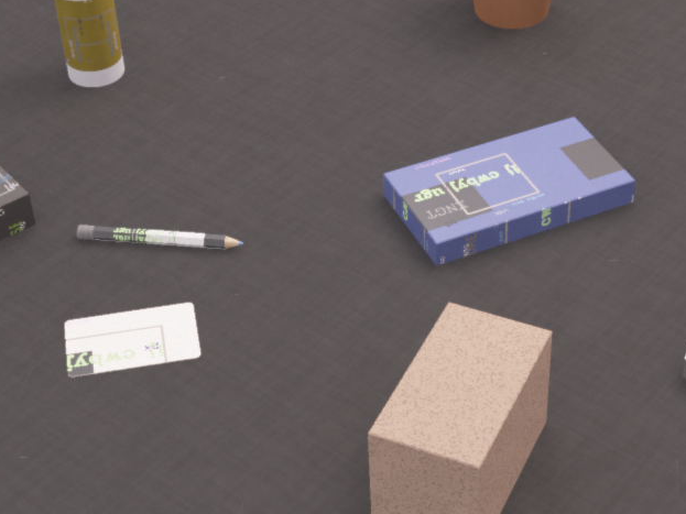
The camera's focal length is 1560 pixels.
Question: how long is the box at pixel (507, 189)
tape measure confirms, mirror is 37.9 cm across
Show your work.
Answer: Distance ~ 113.3 cm
Opposite edges: (404, 221), (609, 155)
Apparent size = sqrt((609 - 404)**2 + (221 - 155)**2) = 215 px
True size = distance * apparent size / focal length = 113.3 * 215 / 1560 = 15.6 cm
